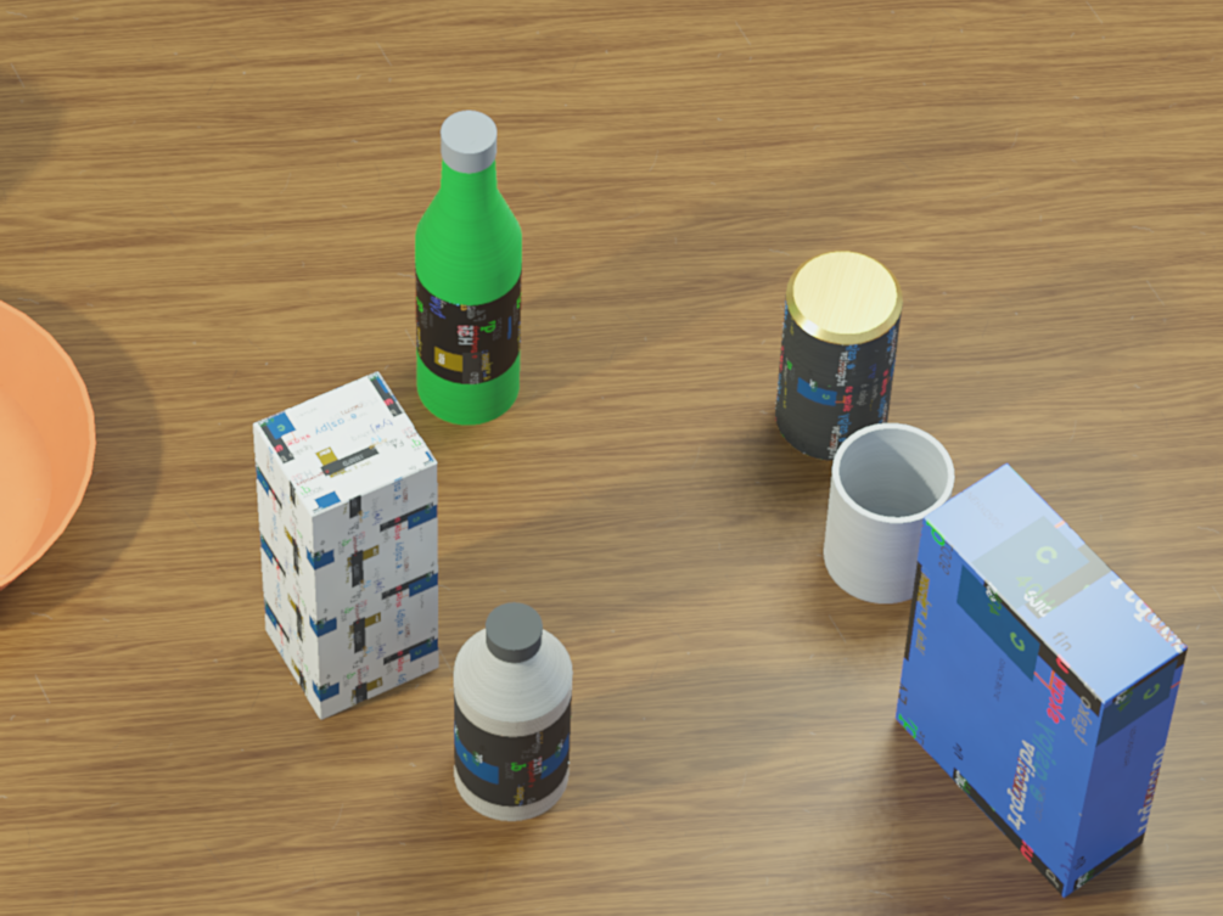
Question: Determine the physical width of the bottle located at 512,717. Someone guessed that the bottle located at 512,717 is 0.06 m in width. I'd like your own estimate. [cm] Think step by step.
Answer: Distance from the camera ~ 248.2 cm
Edges: (454, 711), (570, 711)
Size in the image = 570 - 454 = 116 px
Focal length ~ 4650 px
Actual size = distance from the camera * size in the image / focal length = 248.2 * 116 / 4650 = 6.2 cm
